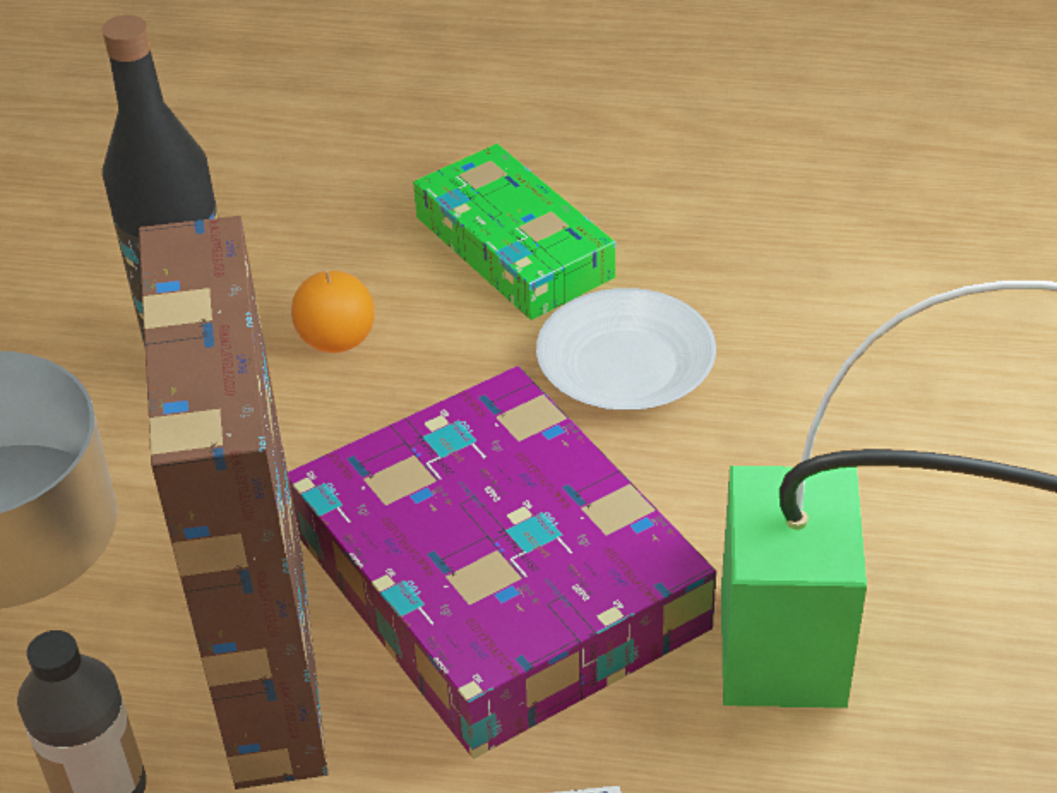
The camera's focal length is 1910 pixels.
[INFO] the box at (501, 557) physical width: 208 mm
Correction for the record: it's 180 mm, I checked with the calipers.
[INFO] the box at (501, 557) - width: 180 mm
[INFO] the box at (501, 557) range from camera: 1127 mm
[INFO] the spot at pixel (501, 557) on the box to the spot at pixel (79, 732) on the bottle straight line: 265 mm
